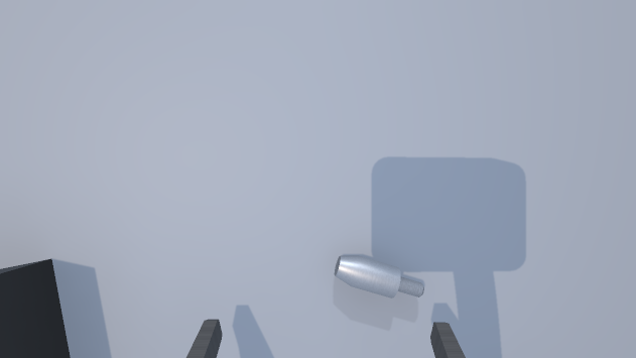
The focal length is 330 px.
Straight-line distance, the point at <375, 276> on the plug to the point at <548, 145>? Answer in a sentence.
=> The 3D distance between the point at <375, 276> on the plug and the point at <548, 145> comes to 9 cm.
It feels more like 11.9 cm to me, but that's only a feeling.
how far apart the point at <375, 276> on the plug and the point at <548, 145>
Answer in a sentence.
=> The straight-line distance between the point at <375, 276> on the plug and the point at <548, 145> is 9 cm.
